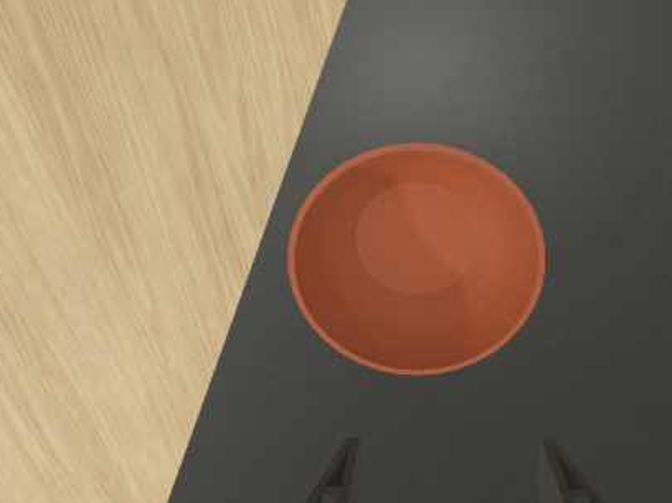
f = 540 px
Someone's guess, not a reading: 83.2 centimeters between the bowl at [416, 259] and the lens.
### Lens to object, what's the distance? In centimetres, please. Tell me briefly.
The depth of the bowl at [416, 259] is 28.6 centimeters.

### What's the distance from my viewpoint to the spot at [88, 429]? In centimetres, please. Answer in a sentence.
Relative to the camera, the spot at [88, 429] sits at a depth of 37.5 centimeters.

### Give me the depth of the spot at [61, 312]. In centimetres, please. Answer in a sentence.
The z-distance from the camera to the spot at [61, 312] is 33.8 centimeters.

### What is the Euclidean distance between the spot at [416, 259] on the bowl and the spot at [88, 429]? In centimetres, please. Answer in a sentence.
A string stretched from the spot at [416, 259] on the bowl to the spot at [88, 429] would measure 24.7 centimeters.

